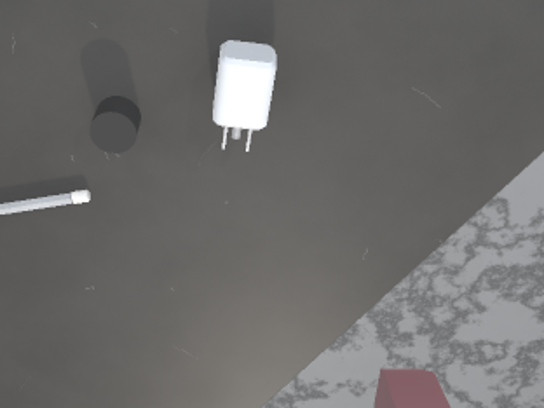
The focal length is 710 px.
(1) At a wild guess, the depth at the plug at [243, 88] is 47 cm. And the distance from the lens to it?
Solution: 35.1 cm.
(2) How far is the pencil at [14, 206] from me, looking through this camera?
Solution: 41.3 cm.
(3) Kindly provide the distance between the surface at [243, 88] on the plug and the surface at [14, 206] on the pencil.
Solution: 16.3 cm.
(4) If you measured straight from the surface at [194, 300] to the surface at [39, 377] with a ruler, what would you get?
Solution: 13.8 cm.
